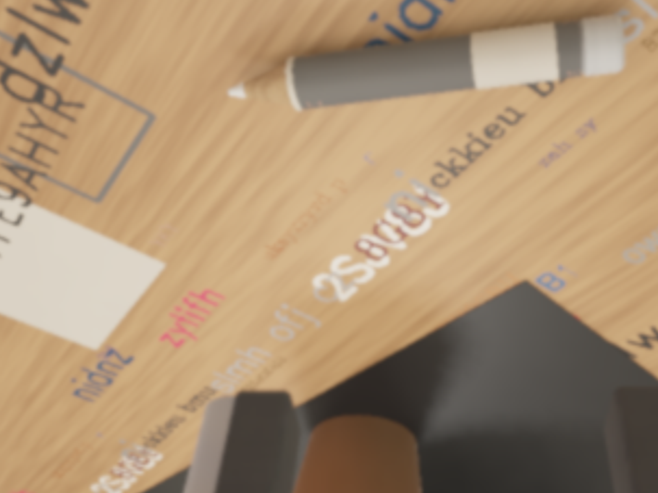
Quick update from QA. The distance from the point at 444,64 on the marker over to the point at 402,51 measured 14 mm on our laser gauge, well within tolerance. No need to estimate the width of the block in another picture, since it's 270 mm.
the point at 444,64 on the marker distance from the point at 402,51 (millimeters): 14
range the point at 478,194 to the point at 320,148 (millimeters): 63
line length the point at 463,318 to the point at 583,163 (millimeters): 104
